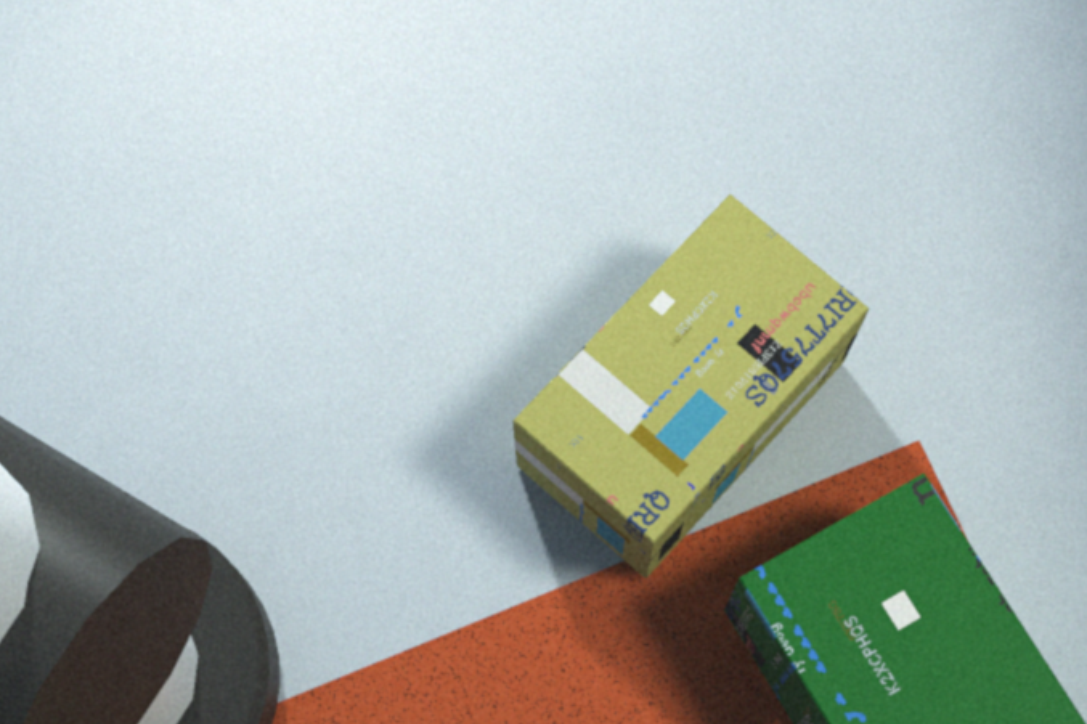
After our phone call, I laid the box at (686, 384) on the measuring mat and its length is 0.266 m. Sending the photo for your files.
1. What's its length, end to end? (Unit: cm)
26.6 cm
